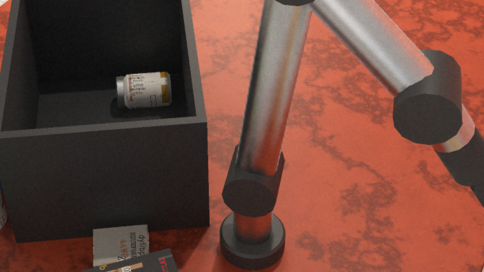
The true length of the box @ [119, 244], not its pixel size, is 0.08 metres.
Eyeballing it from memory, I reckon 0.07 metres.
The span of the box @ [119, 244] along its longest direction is 0.08 metres.
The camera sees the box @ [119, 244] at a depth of 1.21 metres.
